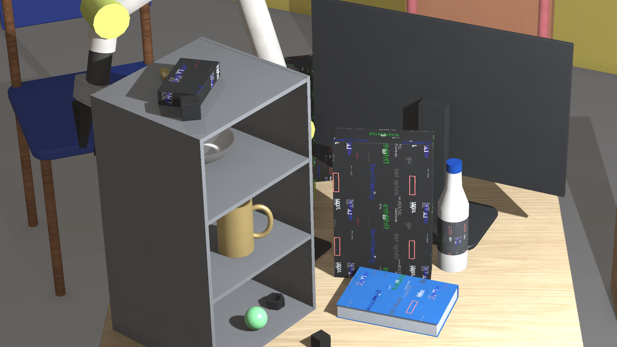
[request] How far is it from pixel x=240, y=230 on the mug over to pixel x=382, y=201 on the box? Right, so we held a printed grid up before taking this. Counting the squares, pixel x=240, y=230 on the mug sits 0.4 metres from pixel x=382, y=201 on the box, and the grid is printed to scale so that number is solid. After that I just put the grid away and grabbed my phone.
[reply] I get 0.4 metres.
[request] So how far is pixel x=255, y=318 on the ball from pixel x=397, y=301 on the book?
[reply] I get 0.3 metres.
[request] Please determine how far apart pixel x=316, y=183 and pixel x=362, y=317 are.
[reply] It comes to 0.7 metres.
